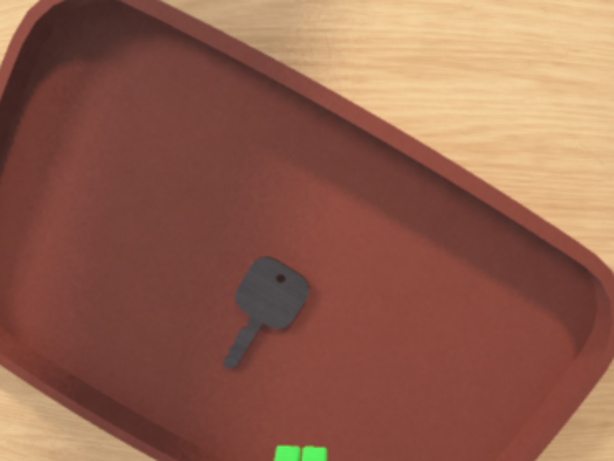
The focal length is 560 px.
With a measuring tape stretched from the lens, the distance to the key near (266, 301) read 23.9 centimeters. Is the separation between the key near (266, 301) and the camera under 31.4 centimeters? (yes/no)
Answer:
Yes
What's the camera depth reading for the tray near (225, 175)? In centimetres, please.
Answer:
Approximately 23.1 centimeters
